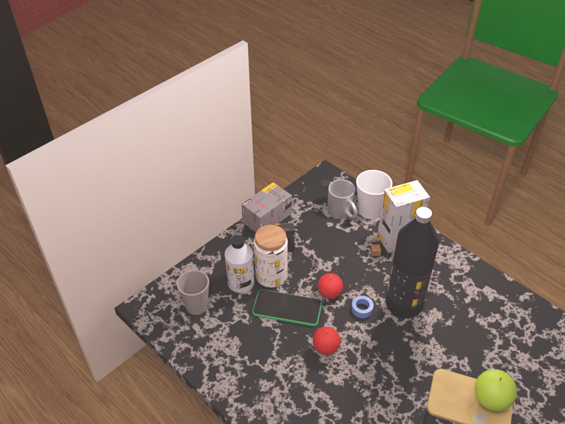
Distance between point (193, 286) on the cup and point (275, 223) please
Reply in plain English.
The 3D distance between point (193, 286) on the cup and point (275, 223) comes to 30.1 centimetres.
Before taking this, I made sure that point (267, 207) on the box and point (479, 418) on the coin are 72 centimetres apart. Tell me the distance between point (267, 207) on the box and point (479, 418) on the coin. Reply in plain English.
The Euclidean distance from point (267, 207) on the box to point (479, 418) on the coin measures 72 centimetres.
